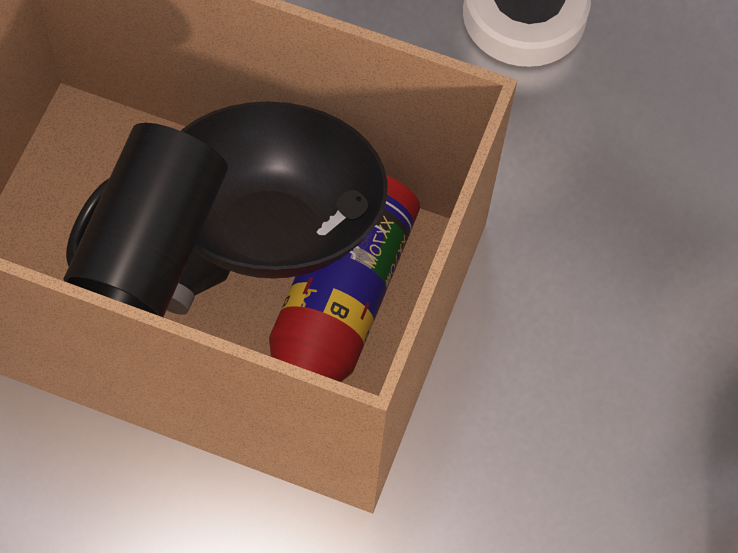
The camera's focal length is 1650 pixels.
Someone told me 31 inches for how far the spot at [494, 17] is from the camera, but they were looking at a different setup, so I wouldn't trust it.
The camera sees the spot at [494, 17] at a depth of 54 inches.
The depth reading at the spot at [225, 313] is 51 inches.
